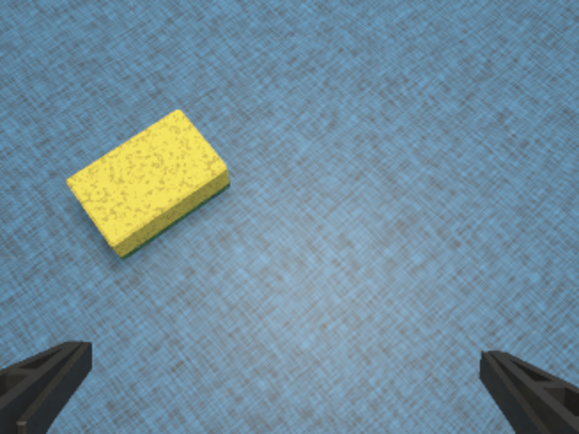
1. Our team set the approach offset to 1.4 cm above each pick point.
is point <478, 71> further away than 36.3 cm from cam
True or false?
true
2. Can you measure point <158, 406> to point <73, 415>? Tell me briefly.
5.1 cm or so.
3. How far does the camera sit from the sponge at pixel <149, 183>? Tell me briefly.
Maybe 39.9 cm.
